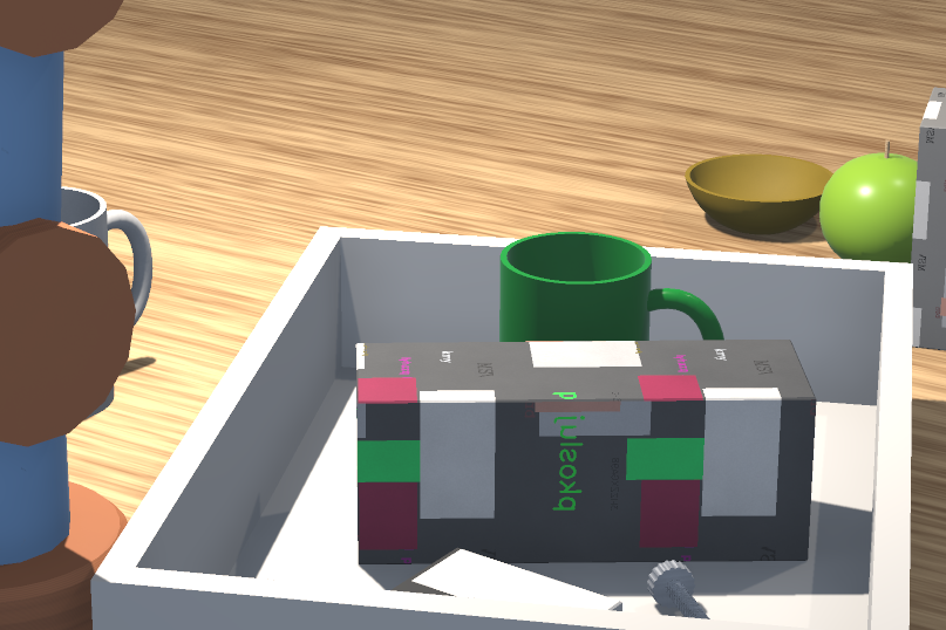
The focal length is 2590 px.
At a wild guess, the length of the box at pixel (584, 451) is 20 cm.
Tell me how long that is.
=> 19.6 cm
